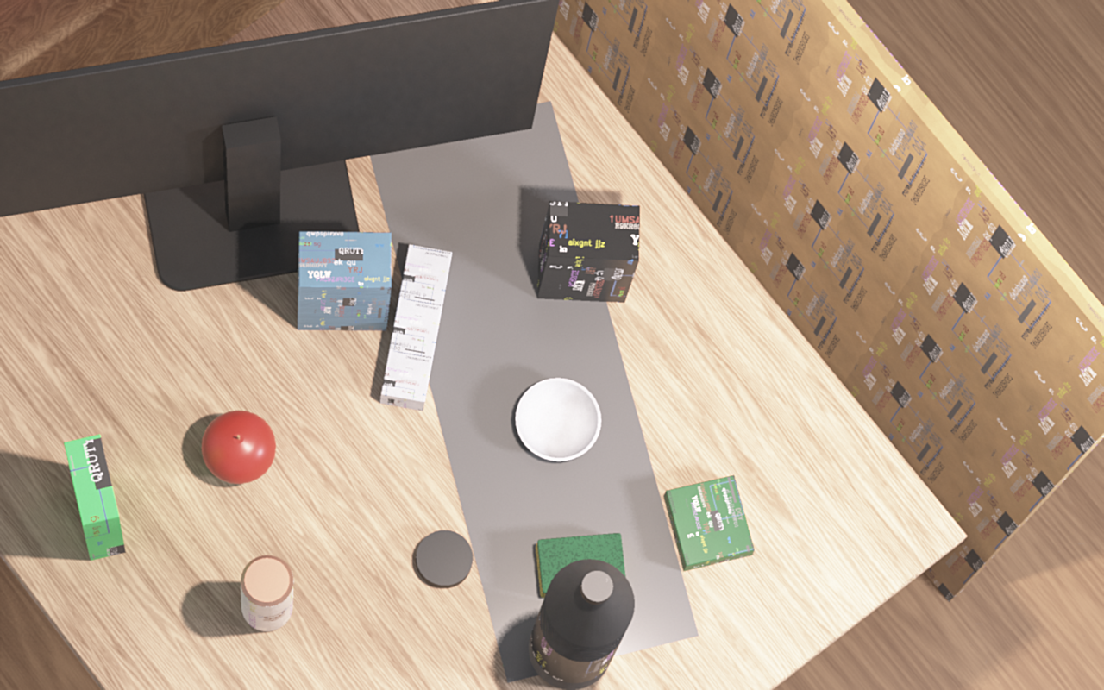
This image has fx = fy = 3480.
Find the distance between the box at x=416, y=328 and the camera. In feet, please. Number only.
12
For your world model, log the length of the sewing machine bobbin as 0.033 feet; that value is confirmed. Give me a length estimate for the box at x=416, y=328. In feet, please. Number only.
0.6
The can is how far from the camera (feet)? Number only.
11.4
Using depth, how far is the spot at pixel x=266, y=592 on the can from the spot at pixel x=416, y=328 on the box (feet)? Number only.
1.2
